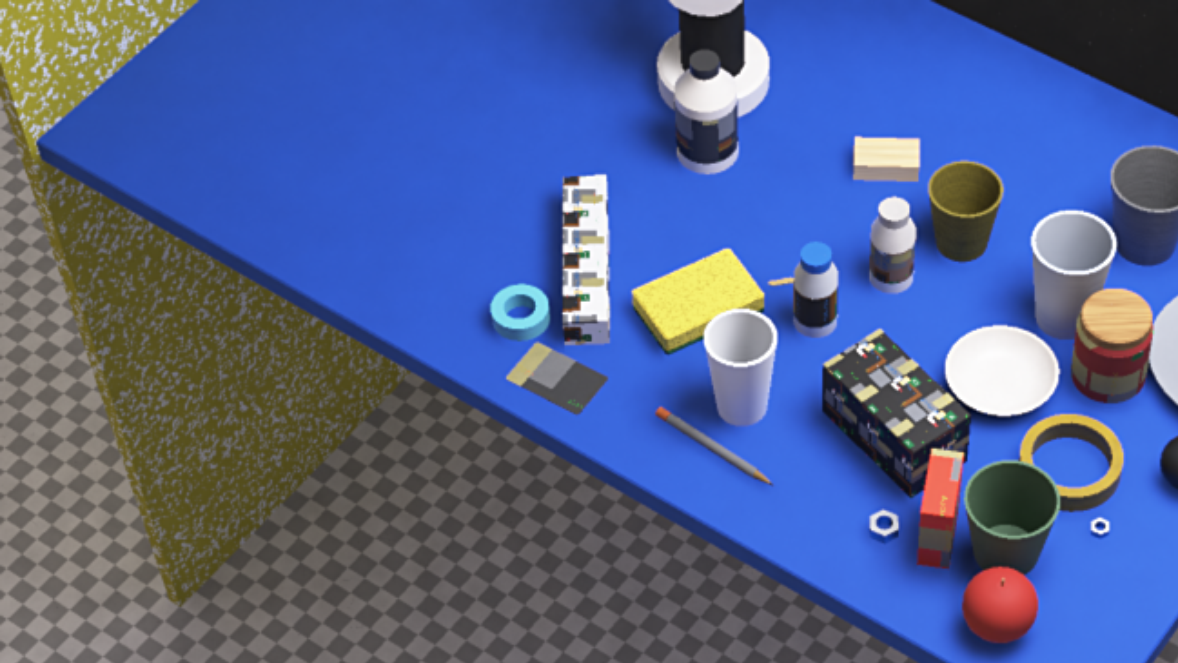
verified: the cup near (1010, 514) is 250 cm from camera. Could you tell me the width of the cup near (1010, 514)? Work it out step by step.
Distance from the camera = 250.0 cm (as stated)
Edges: (966, 510), (1054, 522)
Size in pixels = sqrt((1054 - 966)^2 + (522 - 510)^2) = 89 px
Focal length ≈ 2700 px
Physical size = distance from the camera * size in pixels / focal length = 250.0 * 89 / 2700 = 8.2 cm
